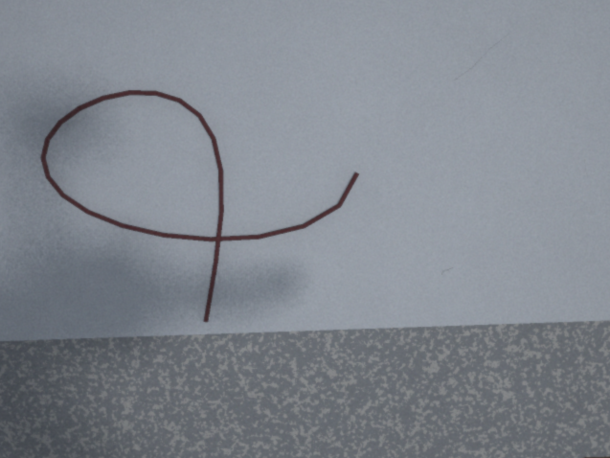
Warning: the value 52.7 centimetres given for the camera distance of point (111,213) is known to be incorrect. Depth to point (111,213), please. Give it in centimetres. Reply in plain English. The depth of point (111,213) is 37.8 centimetres.
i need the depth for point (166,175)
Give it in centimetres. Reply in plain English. Along the camera's viewing axis, point (166,175) is 37.4 centimetres out.
